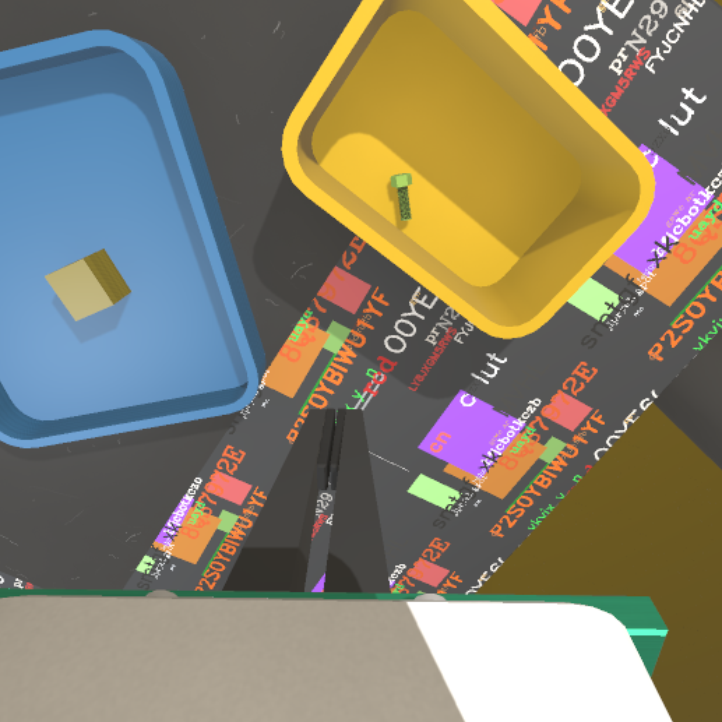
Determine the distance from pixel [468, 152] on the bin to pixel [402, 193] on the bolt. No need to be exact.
4 cm
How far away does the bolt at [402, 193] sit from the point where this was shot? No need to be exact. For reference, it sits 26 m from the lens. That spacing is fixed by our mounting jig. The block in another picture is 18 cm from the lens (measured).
That 26 m doesn't fit this picture. I'd estimate 26 cm.
